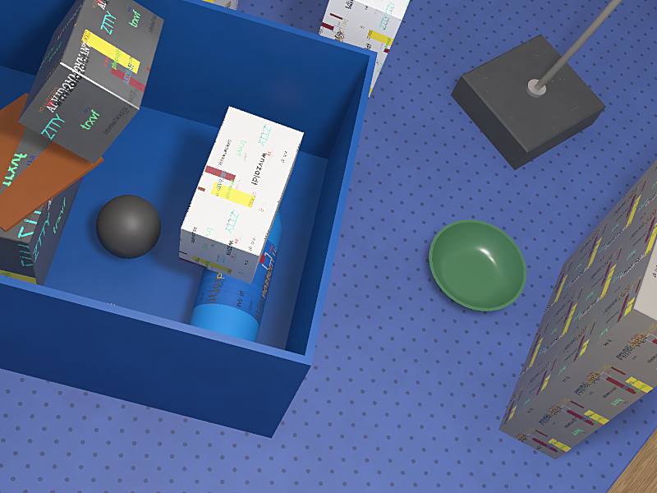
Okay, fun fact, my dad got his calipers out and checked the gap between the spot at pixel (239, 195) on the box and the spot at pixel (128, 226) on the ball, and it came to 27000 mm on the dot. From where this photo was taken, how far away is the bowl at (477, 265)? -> 1042 mm
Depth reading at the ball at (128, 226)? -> 921 mm
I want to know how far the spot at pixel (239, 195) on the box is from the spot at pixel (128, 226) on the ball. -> About 121 mm, going by the photo. Is 27000 mm a typo?
